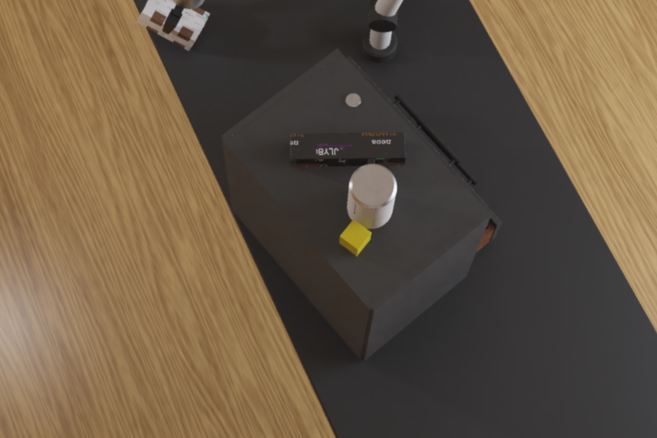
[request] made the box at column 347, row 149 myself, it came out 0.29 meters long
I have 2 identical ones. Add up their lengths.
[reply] 0.58 meters.
